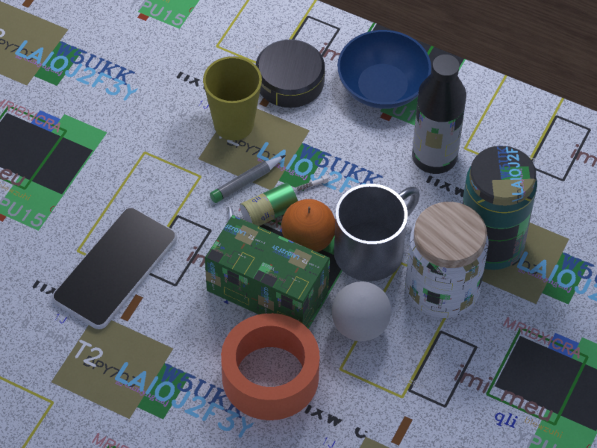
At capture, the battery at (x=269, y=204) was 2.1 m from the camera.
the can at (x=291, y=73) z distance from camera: 2.2 m
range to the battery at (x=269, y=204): 2.1 m
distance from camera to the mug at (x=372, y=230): 2.11 m
